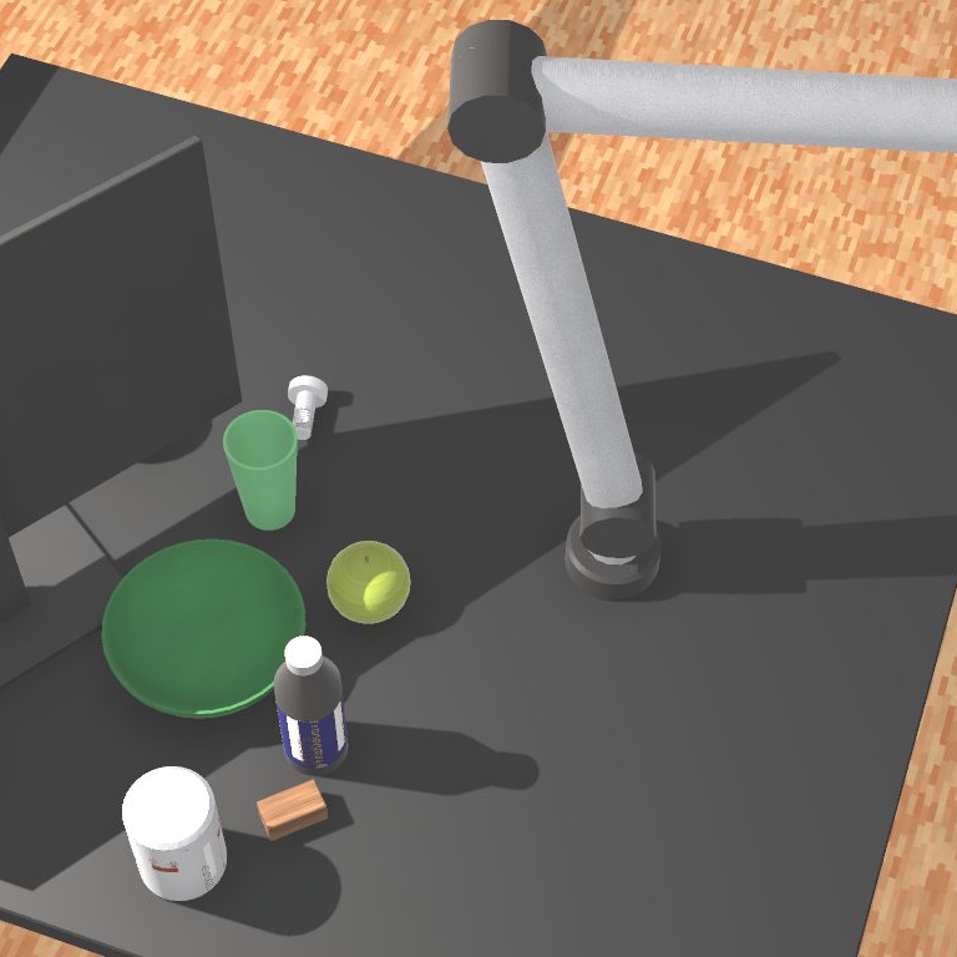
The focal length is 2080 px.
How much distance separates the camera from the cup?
1.93 m

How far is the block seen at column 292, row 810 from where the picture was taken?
1.76 m

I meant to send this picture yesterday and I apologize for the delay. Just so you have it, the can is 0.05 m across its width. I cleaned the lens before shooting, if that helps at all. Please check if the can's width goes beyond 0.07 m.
no

